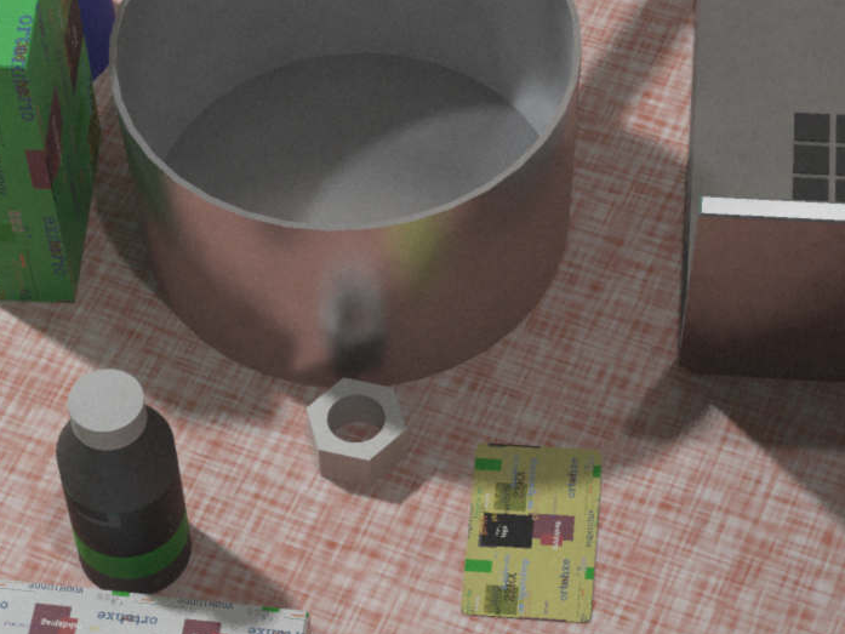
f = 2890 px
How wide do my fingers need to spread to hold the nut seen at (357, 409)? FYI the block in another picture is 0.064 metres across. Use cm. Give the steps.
Distance: about 122.8 cm
Endpoints: (312, 445), (402, 419)
Apparent span = sqrt((402 - 312)^2 + (445 - 419)^2) = 94 px
Real span = distance * apparent span / focal length = 122.8 * 94 / 2890 = 4.0 cm
